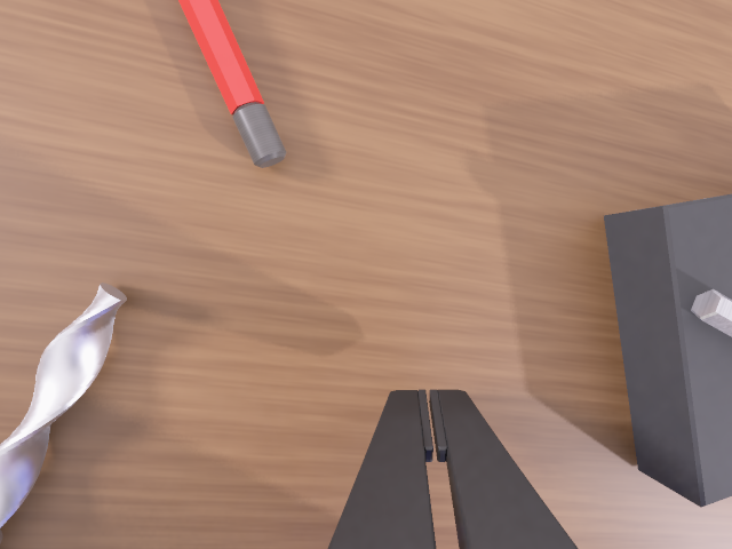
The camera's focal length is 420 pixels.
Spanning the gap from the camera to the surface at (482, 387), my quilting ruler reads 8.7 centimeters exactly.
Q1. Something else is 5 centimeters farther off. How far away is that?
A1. Going by the figure you gave, it's 13.7 centimeters.

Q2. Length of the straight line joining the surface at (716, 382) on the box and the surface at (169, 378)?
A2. I get 10.2 centimeters.

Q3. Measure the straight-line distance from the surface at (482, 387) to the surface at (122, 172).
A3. 7.9 centimeters

